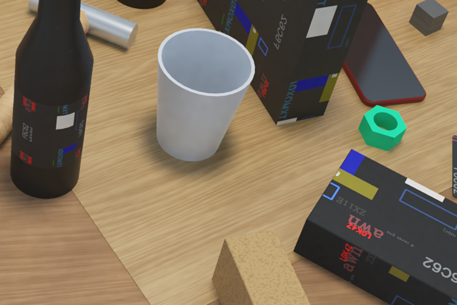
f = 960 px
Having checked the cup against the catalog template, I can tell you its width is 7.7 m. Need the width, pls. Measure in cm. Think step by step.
7.7 m can't be right, so I'll go by the picture.
Distance ~ 83.7 cm
Edges: (157, 94), (243, 95)
Apparent size = sqrt((243 - 157)**2 + (95 - 94)**2) = 86 px
Actual size = distance * apparent size / focal length = 83.7 * 86 / 960 = 7.5 cm
